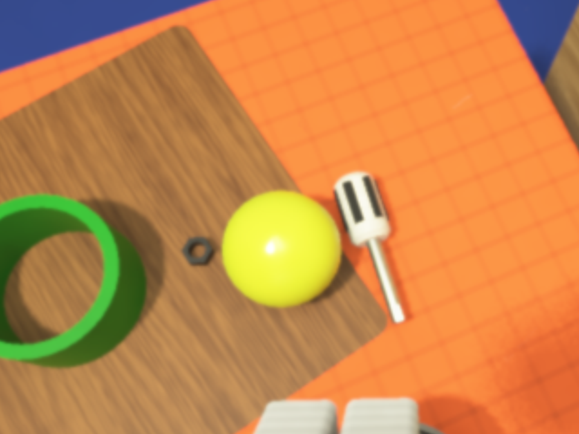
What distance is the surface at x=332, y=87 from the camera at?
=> 478 millimeters.
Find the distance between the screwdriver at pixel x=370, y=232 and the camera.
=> 418 millimeters.
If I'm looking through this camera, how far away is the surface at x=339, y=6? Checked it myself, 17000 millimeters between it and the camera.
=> Roughly 497 millimeters. The 17000 millimeters figure must have the wrong number or unit.
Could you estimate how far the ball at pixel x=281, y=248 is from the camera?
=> 379 millimeters.
